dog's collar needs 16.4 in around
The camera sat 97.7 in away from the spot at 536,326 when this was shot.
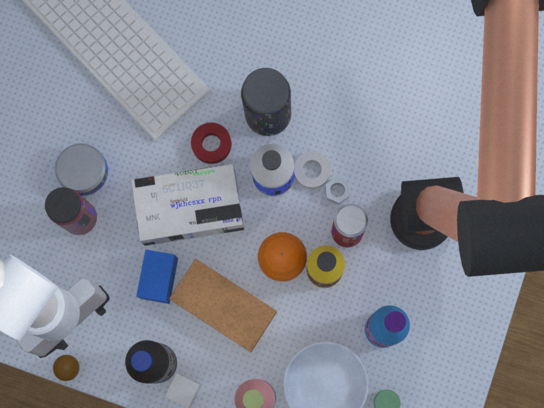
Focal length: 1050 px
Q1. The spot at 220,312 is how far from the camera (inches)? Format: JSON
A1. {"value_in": 67.4}

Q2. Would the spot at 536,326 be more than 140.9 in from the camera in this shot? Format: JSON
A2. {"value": false}

